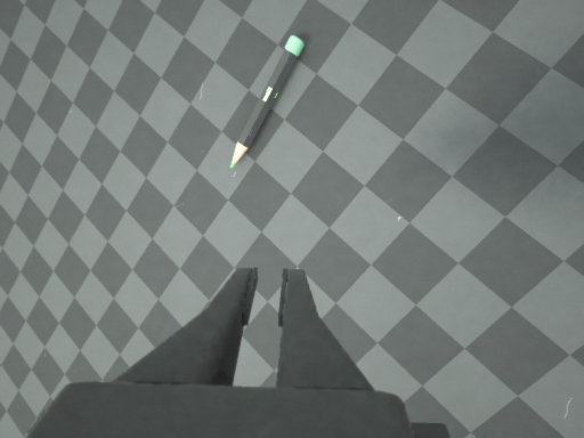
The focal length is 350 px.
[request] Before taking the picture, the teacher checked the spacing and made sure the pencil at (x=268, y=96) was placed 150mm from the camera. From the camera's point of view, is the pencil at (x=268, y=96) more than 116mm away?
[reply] yes
